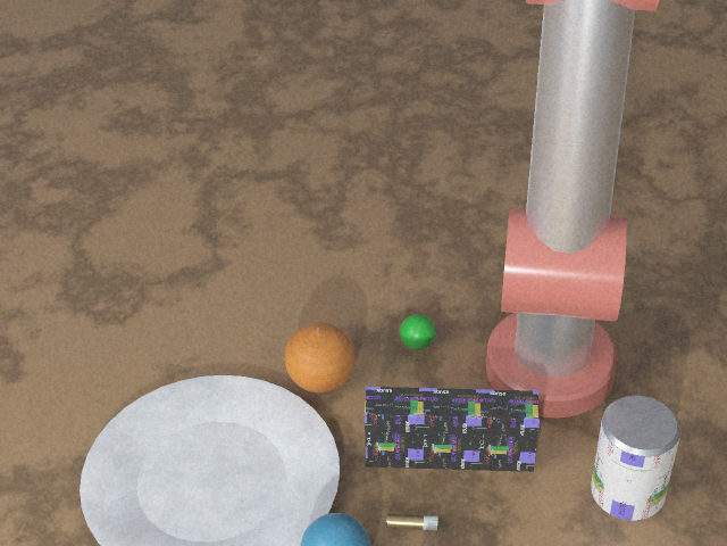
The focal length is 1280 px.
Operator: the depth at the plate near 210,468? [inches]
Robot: 51.8 inches
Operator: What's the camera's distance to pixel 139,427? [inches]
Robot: 53 inches
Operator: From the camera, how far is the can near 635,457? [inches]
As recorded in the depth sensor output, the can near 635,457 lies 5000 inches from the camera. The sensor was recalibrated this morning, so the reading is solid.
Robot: That 5000 inches doesn't fit this picture. I'd estimate 46.9 inches.
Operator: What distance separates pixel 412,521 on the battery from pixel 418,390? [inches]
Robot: 5.1 inches
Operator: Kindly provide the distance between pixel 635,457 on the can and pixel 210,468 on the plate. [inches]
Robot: 16.9 inches
